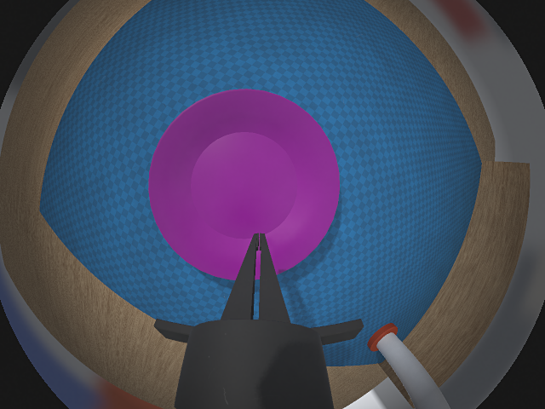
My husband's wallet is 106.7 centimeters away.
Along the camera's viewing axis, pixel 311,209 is 22 centimeters out.
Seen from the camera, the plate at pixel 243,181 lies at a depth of 21 centimeters.
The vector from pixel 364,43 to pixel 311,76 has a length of 17.1 centimeters.
